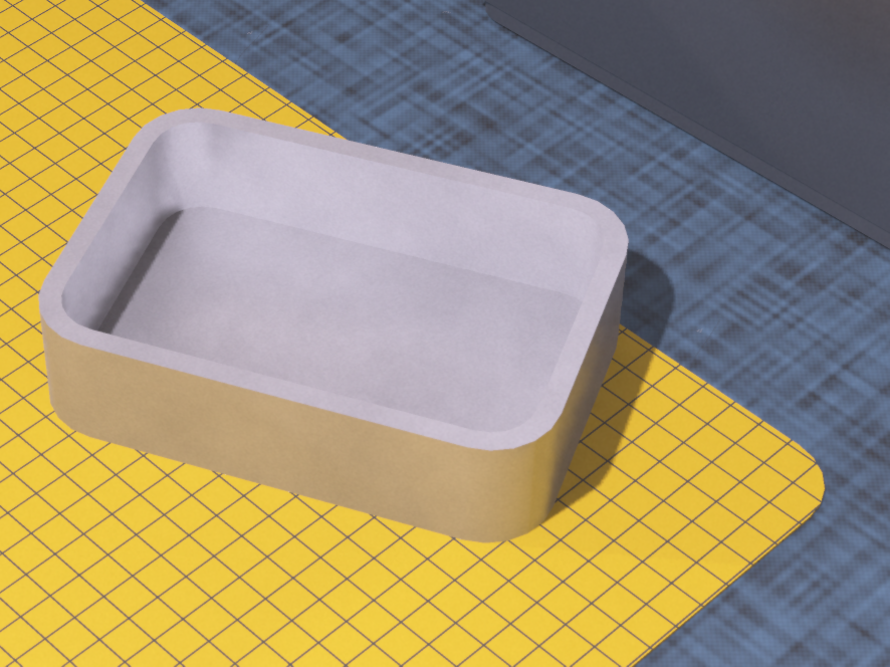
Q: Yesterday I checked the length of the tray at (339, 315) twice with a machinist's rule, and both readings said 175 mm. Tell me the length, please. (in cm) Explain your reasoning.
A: Physical span = 17.5 cm (as stated)
There's nothing to calculate: the length is 17.5 cm.
